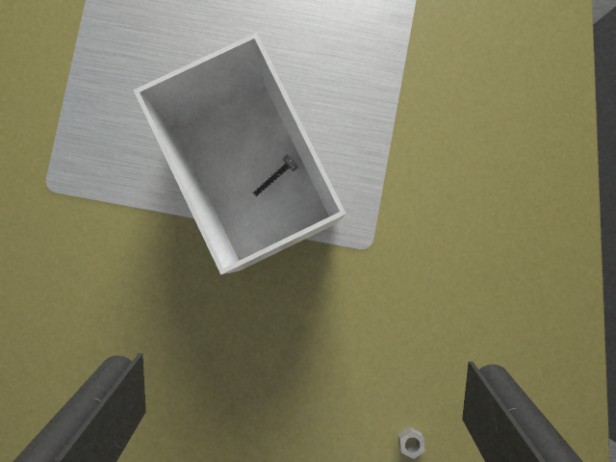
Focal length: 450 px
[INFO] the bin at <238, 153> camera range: 38.5 centimeters
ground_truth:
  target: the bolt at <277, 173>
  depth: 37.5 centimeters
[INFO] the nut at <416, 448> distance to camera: 37.1 centimeters
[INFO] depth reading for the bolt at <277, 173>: 37.5 centimeters
